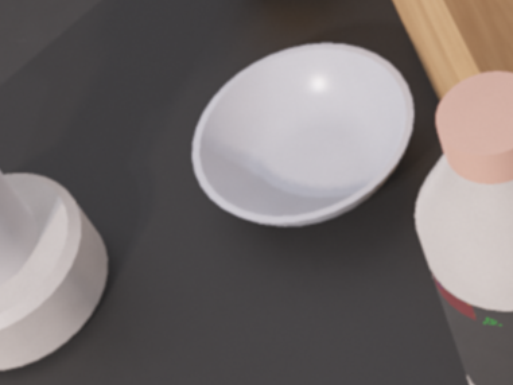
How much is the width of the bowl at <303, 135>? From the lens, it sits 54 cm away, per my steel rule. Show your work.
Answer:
Depth ≈ 54.0 cm (as stated)
Endpoints: (201, 186), (405, 84)
Apparent size = √((405 - 201)² + (186 - 84)²) = 228 px
Focal length ≈ 1200 px
Real size = depth × apparent size / focal length = 54.0 × 228 / 1200 = 10.3 cm
